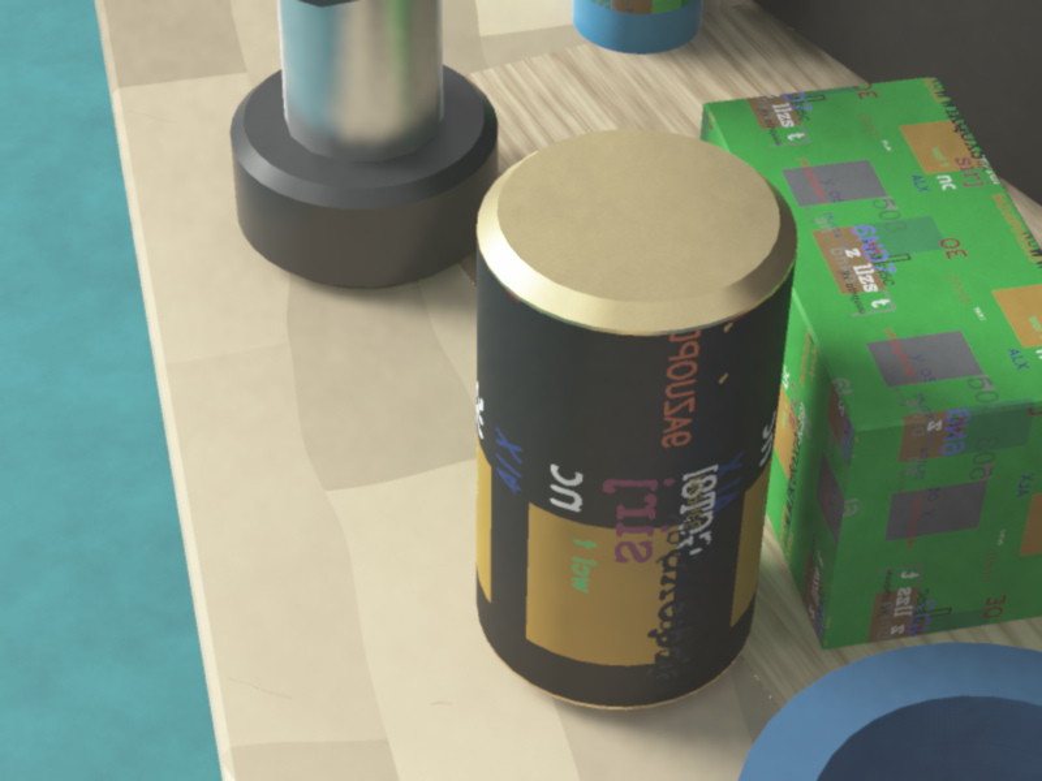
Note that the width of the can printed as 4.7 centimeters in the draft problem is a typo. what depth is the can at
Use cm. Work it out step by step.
Real size ≈ 6.4 cm
Edges: (477, 419), (776, 419)
Size in pixels = 776 - 477 = 299 px
Focal length ≈ 2320 px
Distance from the camera = focal length · real size / size in pixels = 2320 · 6.4 / 299 = 49.7 cm
